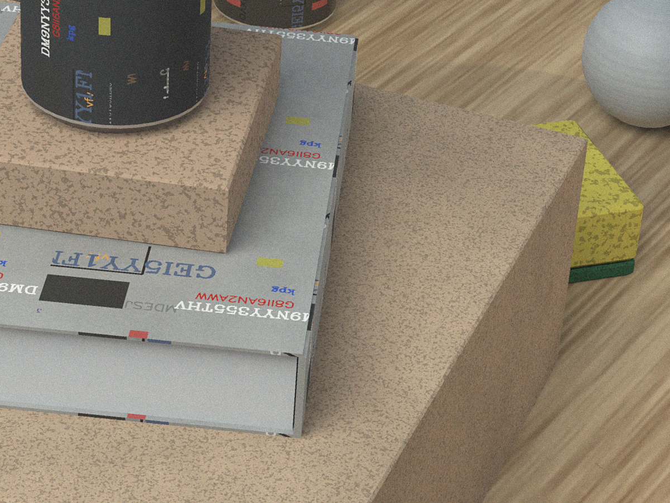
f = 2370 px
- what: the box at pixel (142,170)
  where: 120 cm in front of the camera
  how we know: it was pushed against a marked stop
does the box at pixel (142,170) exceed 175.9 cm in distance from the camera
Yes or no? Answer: No
